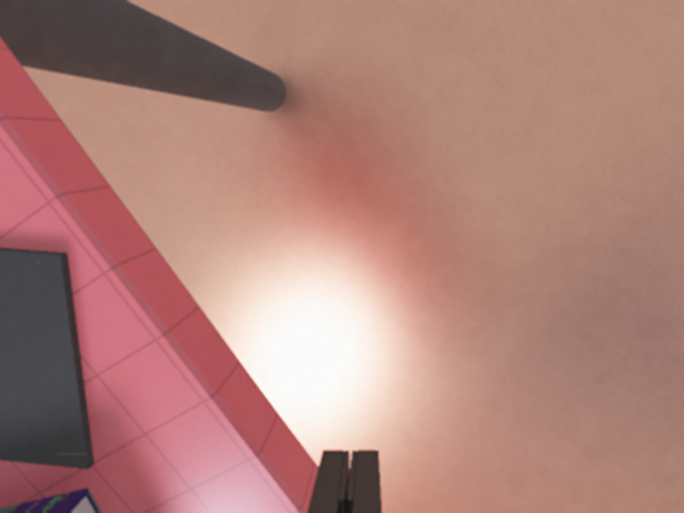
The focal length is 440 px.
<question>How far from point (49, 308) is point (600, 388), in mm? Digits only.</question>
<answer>1268</answer>
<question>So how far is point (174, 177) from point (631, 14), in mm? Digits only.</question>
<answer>1099</answer>
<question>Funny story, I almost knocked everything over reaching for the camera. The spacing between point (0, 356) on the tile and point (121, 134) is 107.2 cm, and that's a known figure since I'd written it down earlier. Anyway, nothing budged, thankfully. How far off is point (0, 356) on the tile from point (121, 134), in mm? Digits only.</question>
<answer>1072</answer>
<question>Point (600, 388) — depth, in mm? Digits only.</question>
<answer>1109</answer>
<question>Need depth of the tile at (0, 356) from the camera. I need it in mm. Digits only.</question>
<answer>182</answer>
